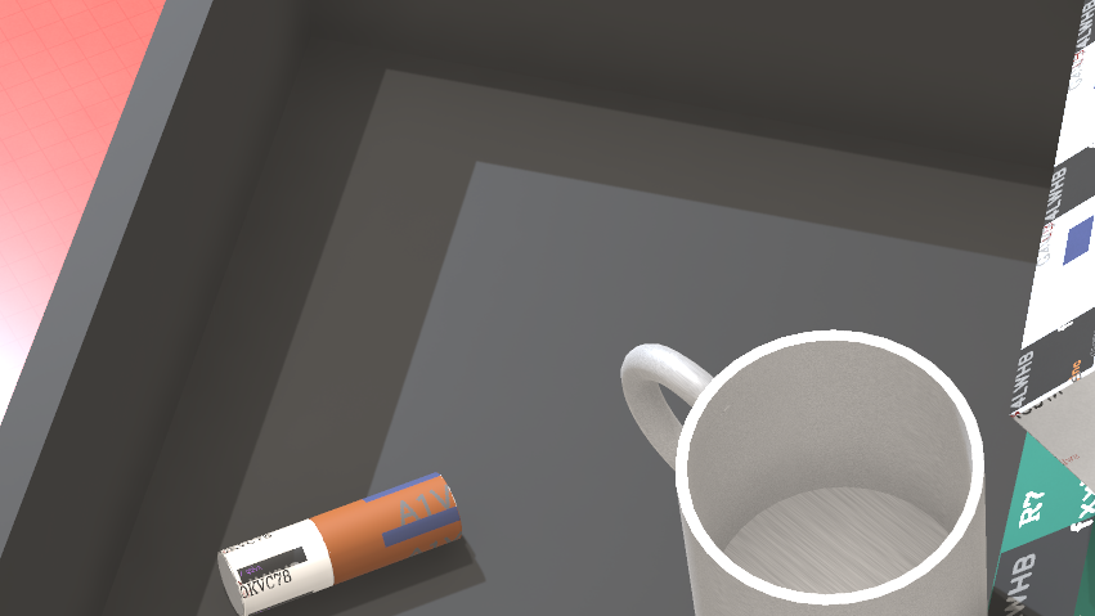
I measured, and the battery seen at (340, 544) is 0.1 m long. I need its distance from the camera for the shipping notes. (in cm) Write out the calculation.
Actual size: about 10.0 cm (from the question)
Opposite edges: (226, 586), (454, 502)
Size in pixels = sqrt((454 - 226)^2 + (586 - 502)^2) = 243 px
Focal length: about 4740 px
Depth = focal length * actual size / size in pixels = 4740 * 10.0 / 243 = 195.1 cm
